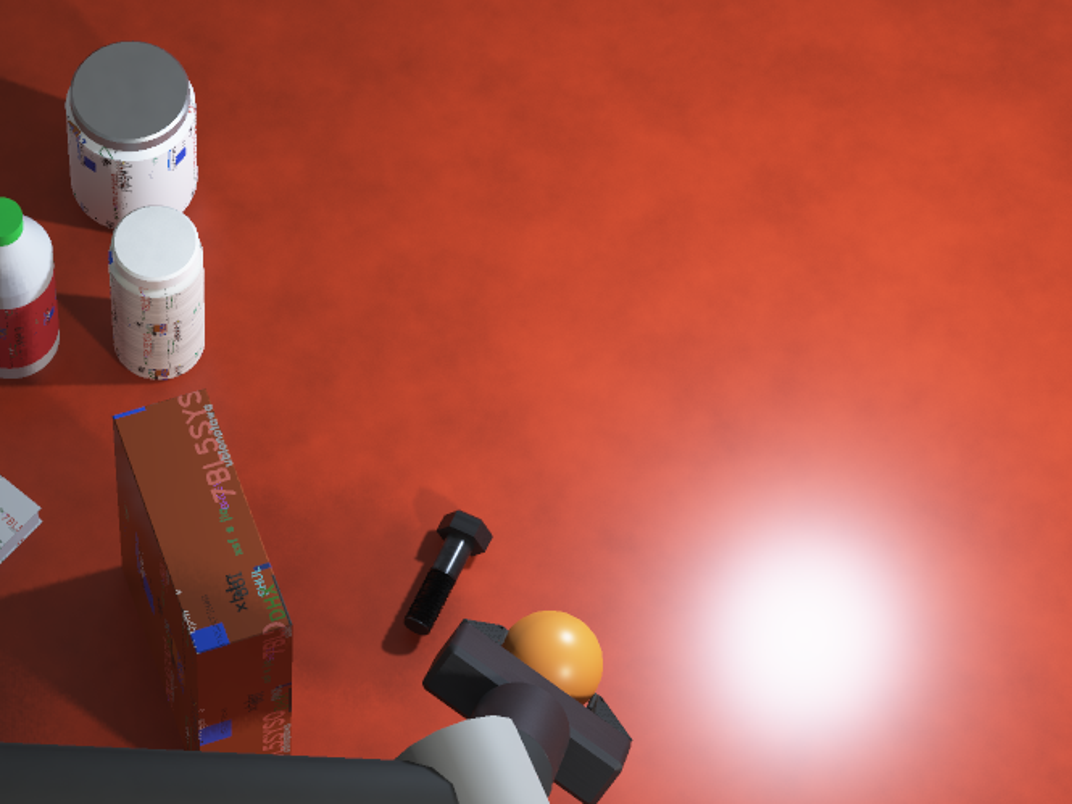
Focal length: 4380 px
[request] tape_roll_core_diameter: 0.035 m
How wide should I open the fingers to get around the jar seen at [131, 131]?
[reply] 0.09 m
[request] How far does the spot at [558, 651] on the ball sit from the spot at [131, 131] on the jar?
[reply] 0.49 m
